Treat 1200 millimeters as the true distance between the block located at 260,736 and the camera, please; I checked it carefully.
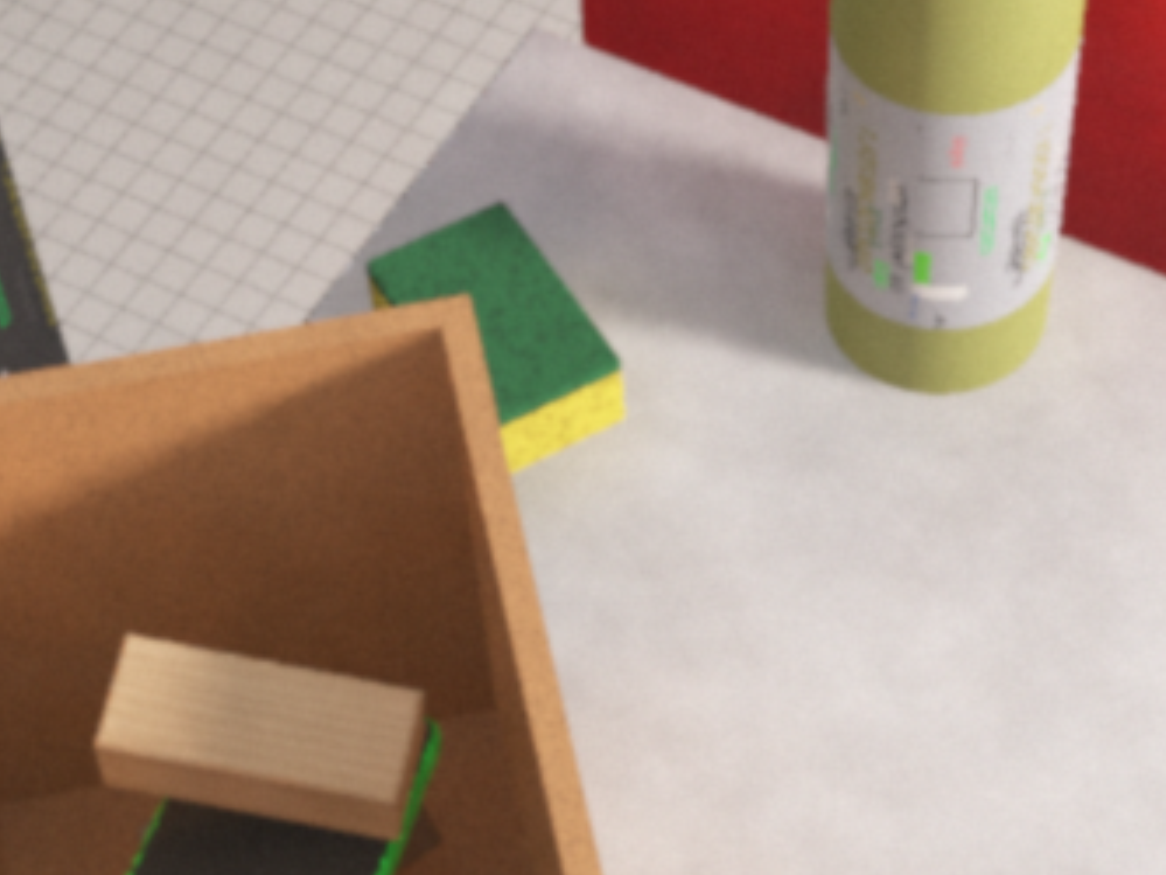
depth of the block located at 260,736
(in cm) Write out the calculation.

Depth = 120.0 cm (from the question)
Answer: 120.0 cm
